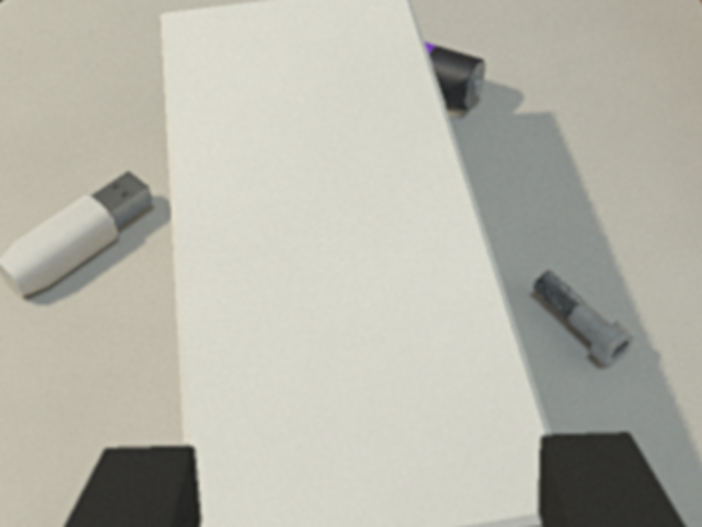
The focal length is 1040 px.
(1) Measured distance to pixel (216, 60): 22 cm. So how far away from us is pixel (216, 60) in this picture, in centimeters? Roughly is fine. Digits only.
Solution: 22
